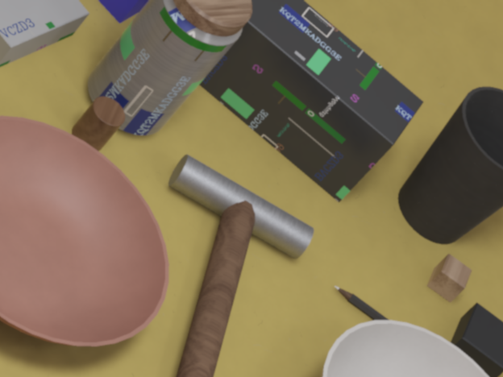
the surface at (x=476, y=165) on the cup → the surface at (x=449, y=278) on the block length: 0.1 metres
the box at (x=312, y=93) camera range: 2.1 metres
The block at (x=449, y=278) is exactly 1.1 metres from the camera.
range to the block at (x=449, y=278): 1.1 metres
